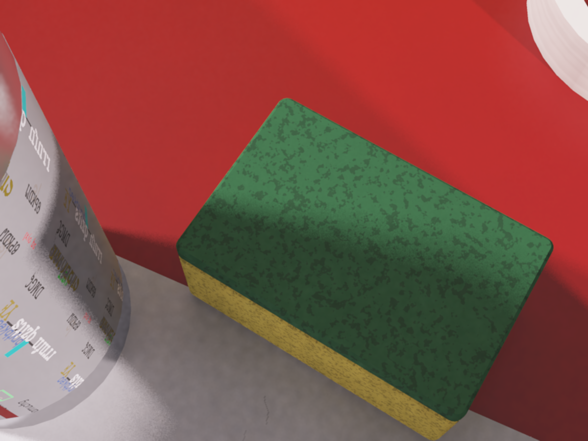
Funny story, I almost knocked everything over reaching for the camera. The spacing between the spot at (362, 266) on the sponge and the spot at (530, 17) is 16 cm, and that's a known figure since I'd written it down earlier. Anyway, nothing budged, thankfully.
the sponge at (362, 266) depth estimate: 27 cm
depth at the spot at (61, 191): 21 cm
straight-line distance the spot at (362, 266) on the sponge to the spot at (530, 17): 16 cm
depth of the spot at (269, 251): 27 cm
